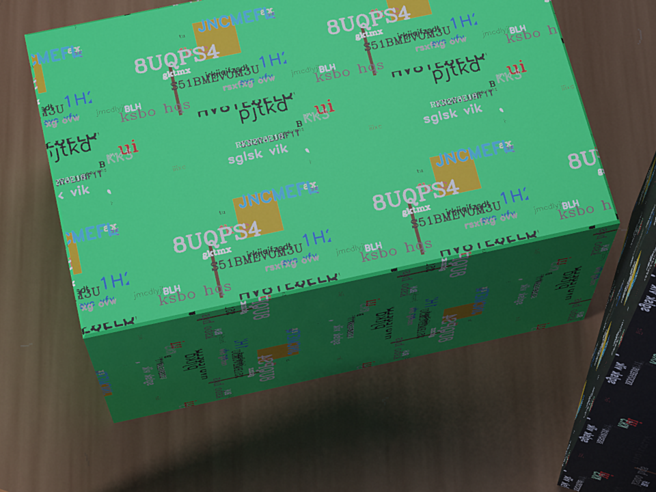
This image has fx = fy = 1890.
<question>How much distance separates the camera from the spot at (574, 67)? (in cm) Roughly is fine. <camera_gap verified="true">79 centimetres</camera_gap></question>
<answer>79 centimetres</answer>
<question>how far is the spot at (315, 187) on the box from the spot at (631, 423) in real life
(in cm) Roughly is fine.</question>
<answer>14 centimetres</answer>
